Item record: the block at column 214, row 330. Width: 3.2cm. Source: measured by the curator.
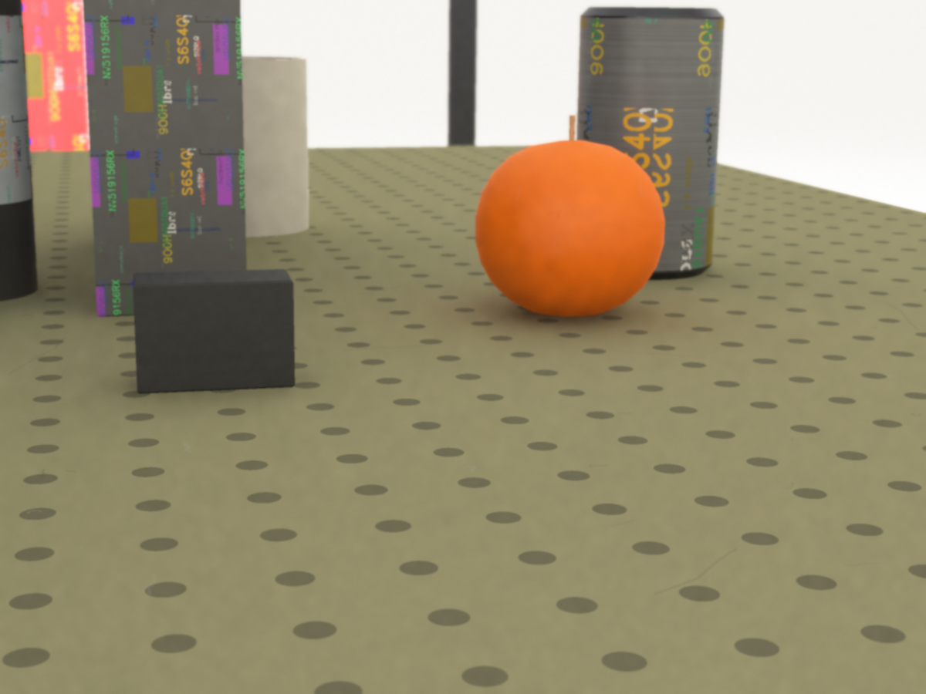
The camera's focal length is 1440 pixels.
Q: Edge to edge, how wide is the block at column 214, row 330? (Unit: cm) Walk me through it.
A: True span = 3.2 cm (as stated)
Answer: 3.2 cm
